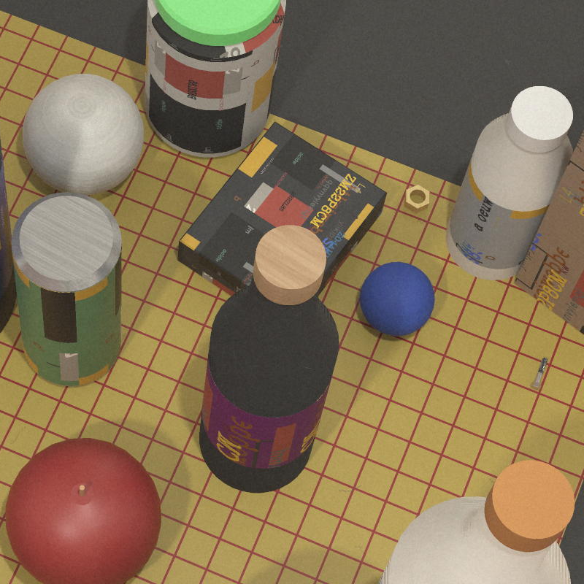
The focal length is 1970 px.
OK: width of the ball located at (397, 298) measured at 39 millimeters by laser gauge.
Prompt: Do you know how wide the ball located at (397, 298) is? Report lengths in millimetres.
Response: 39 millimeters.

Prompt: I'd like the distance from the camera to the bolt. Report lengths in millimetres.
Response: 1054 millimeters.

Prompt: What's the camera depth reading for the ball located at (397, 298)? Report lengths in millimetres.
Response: 1035 millimeters.

